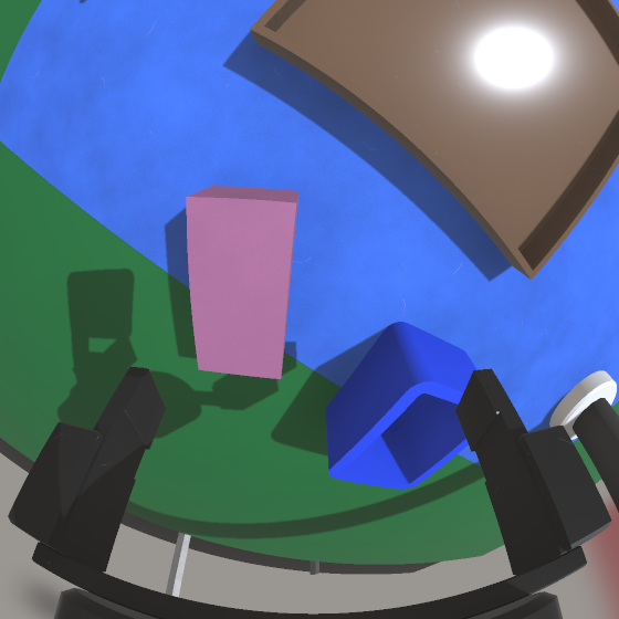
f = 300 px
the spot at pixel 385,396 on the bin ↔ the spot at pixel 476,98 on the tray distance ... 159 millimeters
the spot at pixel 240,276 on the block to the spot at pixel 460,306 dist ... 130 millimeters
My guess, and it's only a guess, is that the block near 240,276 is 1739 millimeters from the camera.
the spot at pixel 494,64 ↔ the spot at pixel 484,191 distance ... 71 millimeters
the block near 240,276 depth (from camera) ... 123 millimeters
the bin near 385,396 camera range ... 147 millimeters
